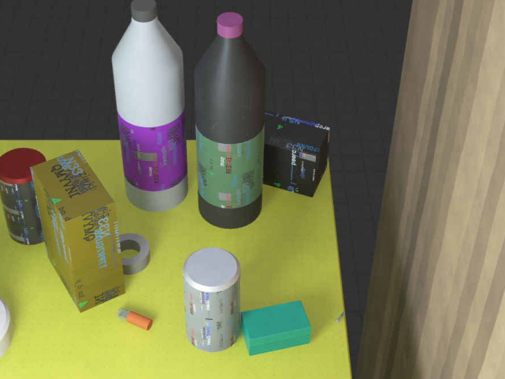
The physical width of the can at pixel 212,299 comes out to 64 millimetres.
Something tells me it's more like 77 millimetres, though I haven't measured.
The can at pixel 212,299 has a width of 64 millimetres.
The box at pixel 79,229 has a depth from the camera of 1112 millimetres.
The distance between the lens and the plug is 1183 millimetres.
